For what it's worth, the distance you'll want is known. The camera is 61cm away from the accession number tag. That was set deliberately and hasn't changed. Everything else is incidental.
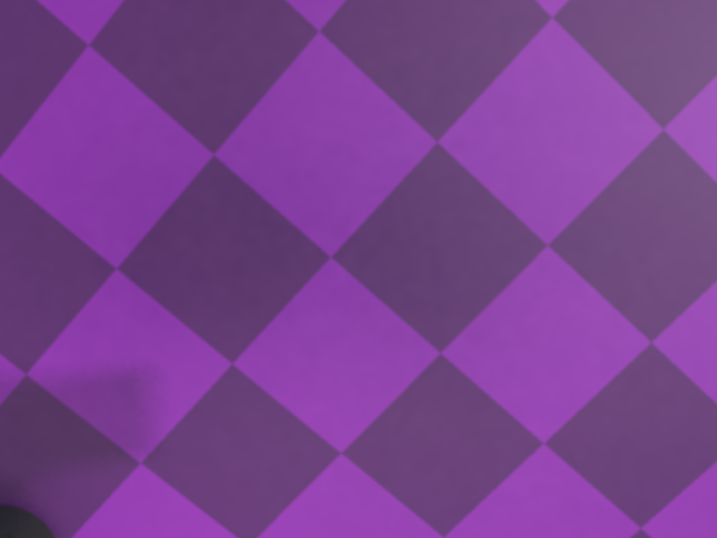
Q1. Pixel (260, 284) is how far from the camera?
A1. Pixel (260, 284) sits about 22cm away.

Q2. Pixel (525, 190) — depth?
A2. I'd estimate 22cm.

